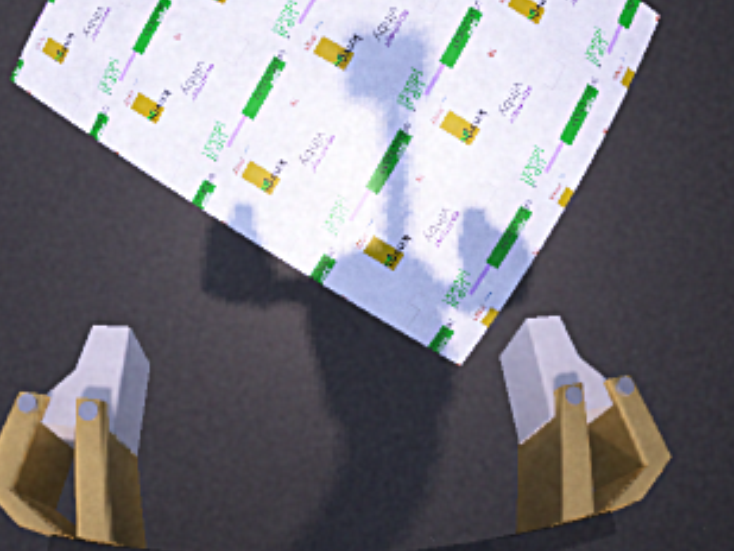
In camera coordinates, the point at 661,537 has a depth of 29.9 centimetres.
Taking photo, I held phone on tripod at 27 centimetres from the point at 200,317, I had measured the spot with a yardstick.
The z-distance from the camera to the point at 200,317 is 27 centimetres.
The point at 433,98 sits 24 centimetres from the camera.
